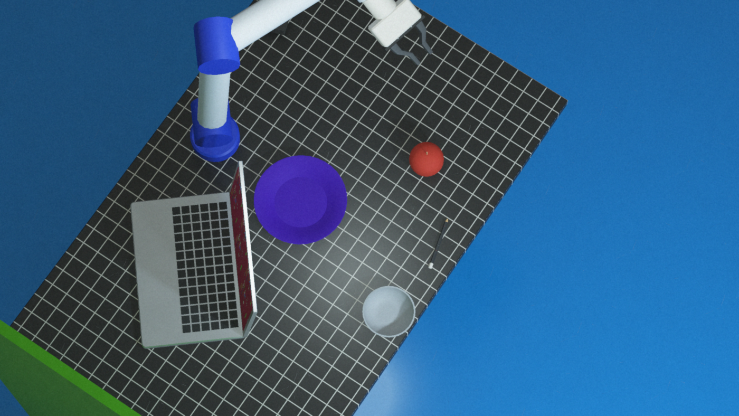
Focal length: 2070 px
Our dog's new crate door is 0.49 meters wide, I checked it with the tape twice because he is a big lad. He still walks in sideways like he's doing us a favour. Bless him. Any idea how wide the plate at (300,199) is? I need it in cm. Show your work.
Distance from the camera ≈ 417.9 cm
Opposite edges: (254, 199), (347, 199)
Span in the image = 347 − 254 = 93 px
Real span = distance from the camera × span in the image / focal length = 417.9 × 93 / 2070 = 18.8 cm
